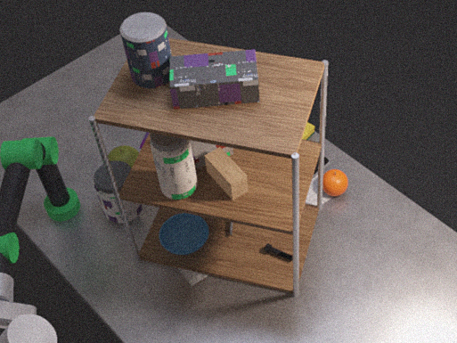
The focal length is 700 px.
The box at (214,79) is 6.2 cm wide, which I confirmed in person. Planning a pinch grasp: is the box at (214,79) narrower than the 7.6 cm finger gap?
yes
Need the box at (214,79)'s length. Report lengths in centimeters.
10.3 cm
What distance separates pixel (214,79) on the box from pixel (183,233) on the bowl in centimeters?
34.8 cm
